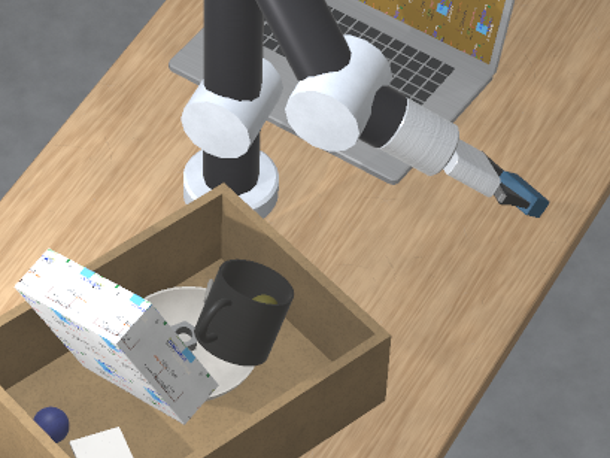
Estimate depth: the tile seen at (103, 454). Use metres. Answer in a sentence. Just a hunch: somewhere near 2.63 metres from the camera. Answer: The camera is separated from the tile seen at (103, 454) by 3.14 metres.
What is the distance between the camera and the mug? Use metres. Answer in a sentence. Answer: Seen from the camera, the mug lies at a depth of 3.11 metres.
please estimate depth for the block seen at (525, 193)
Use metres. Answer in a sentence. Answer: The block seen at (525, 193) sits 3.17 metres from the camera.
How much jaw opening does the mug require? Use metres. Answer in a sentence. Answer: The physical width of the mug comes out to 0.09 metres.
